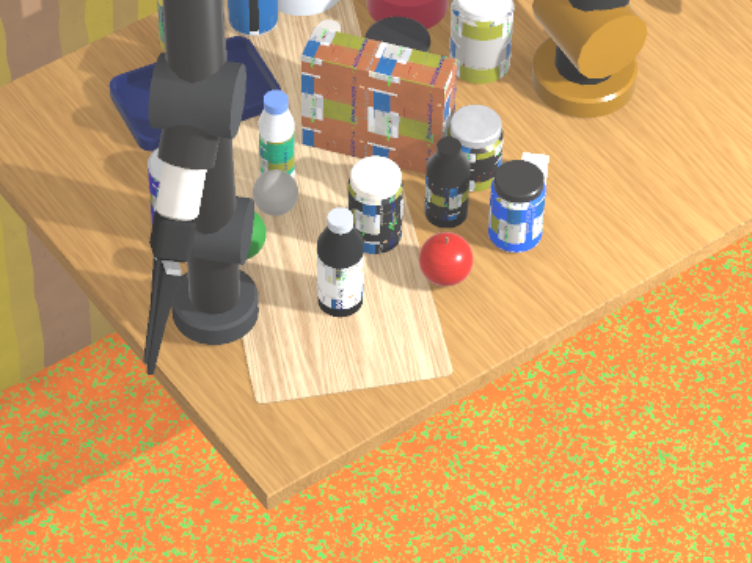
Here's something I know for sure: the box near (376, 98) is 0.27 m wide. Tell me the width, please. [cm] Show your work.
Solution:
Actual size = 27.0 cm (as stated)
So the width is 27.0 cm.
